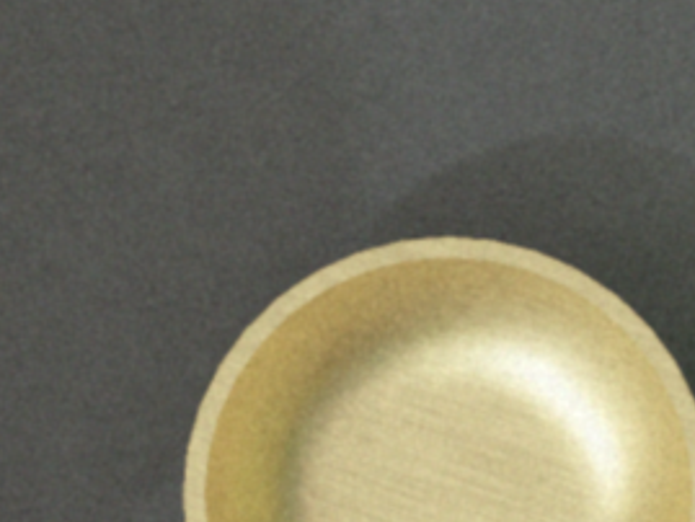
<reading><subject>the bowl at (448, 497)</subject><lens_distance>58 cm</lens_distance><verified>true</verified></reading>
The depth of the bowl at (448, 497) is 58 cm.
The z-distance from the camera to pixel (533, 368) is 58 cm.
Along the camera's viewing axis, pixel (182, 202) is 59 cm out.
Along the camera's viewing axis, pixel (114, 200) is 59 cm out.
